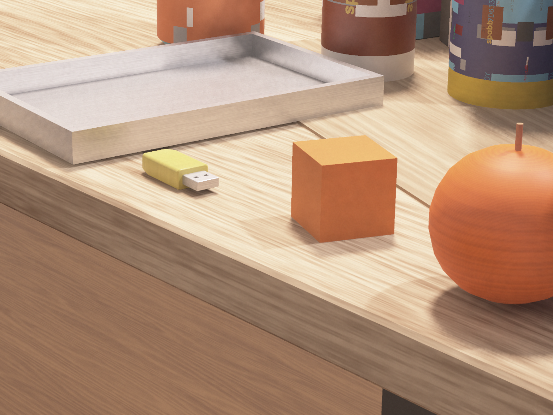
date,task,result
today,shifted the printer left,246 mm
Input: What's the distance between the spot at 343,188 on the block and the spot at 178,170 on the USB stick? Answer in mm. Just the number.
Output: 95
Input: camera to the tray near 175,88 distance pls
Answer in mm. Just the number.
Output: 858
